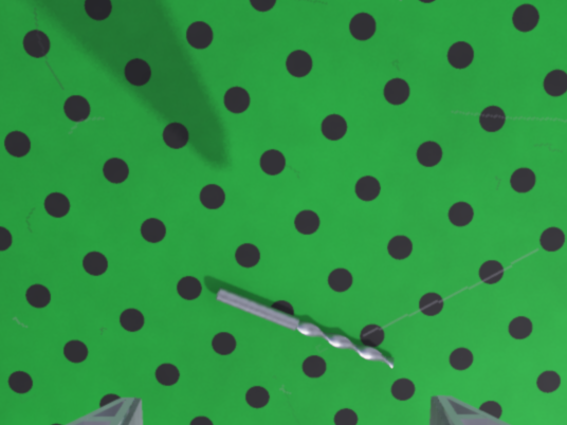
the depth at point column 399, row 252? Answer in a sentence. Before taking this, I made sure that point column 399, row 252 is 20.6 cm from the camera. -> The camera depth at point column 399, row 252 is 20.6 cm.
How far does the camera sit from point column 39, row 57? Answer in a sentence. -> The z-distance from the camera to point column 39, row 57 is 19.7 cm.
